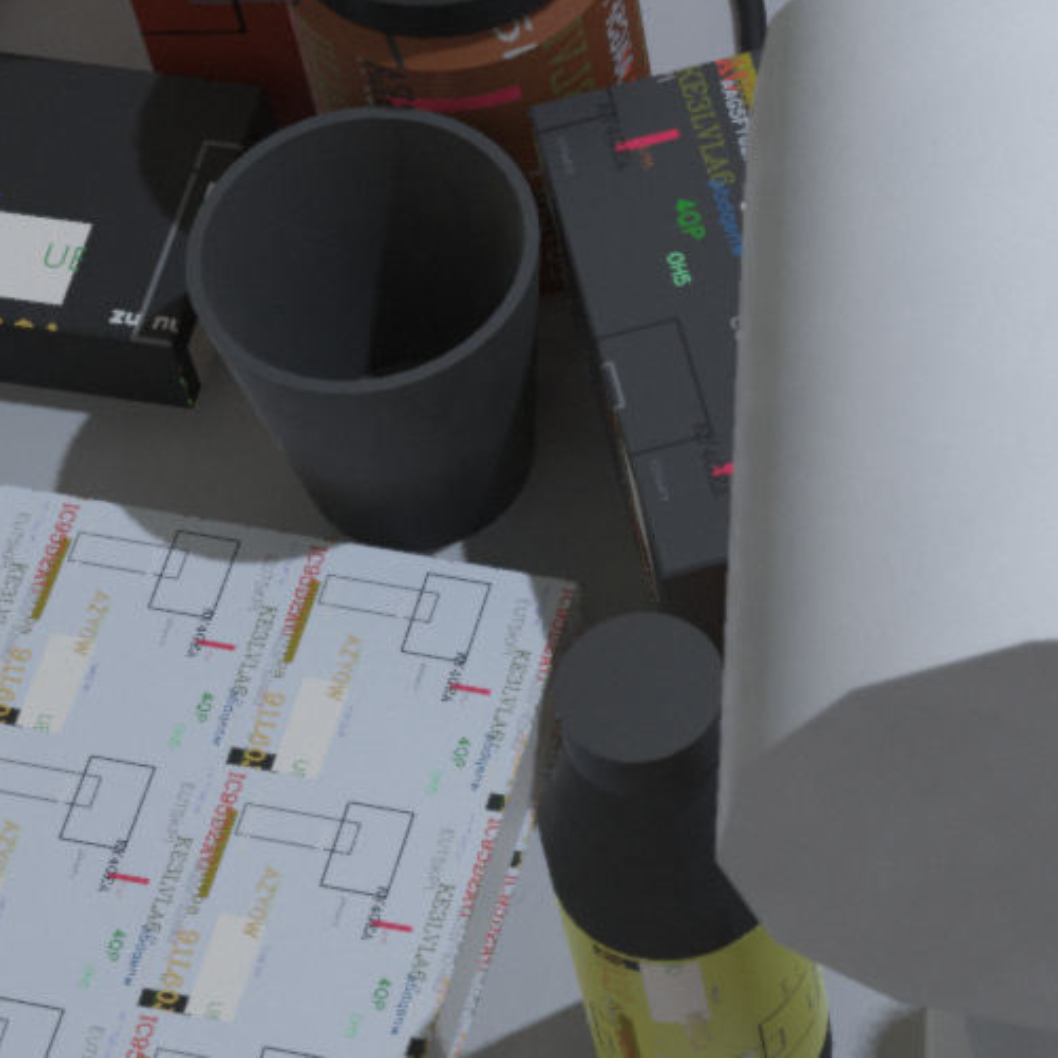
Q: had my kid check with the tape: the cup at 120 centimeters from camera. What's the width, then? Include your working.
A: Distance ≈ 120.0 cm, as given
Opposite edges: (204, 324), (537, 331)
Size in pixels = sqrt((537 - 204)^2 + (331 - 324)^2) = 333 px
Focal length ≈ 4310 px
Actual size = distance * size in pixels / focal length = 120.0 * 333 / 4310 = 9.3 cm
